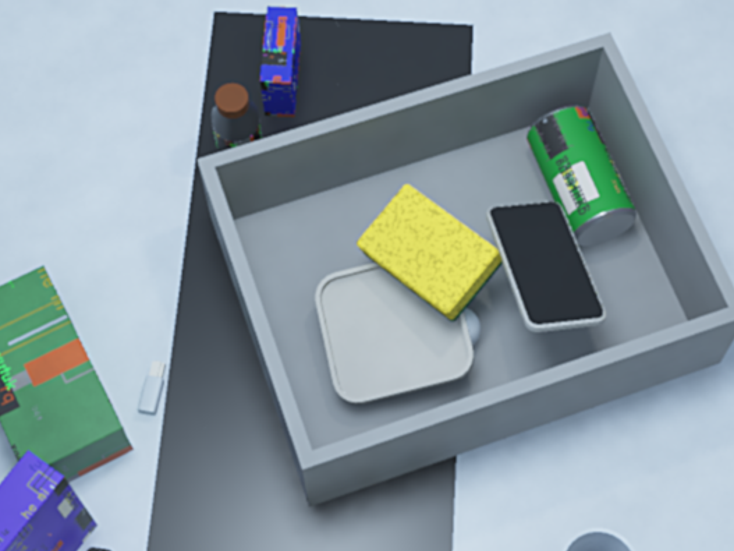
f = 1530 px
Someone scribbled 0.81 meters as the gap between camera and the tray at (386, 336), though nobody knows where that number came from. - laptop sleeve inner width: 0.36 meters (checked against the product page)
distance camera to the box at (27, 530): 1.22 meters.
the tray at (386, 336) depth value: 1.39 meters.
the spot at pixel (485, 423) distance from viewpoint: 1.32 meters.
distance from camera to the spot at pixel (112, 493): 1.38 meters.
